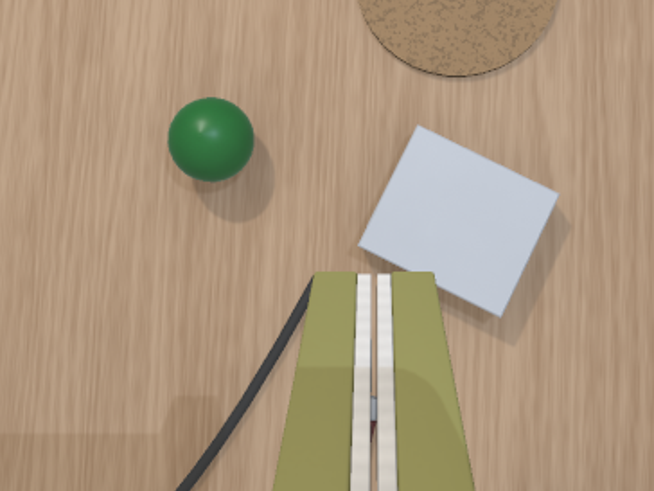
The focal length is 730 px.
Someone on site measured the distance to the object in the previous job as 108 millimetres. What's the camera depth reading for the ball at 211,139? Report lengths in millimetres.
Estimated at 324 millimetres.
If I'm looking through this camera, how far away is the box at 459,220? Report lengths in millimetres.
330 millimetres, roughly.
